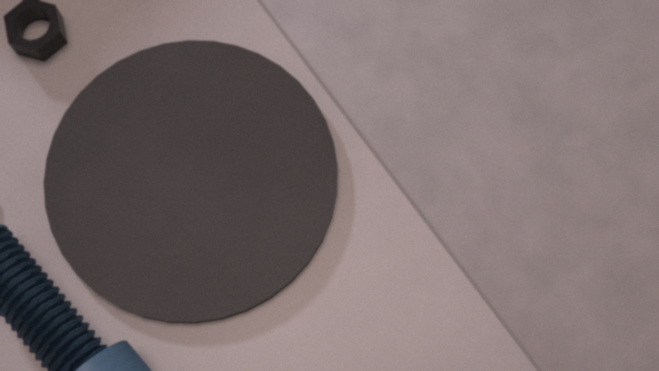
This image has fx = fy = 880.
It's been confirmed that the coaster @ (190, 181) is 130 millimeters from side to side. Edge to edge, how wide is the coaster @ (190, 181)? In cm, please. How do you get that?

True span = 13.0 cm (from the question)
Answer: 13.0 cm
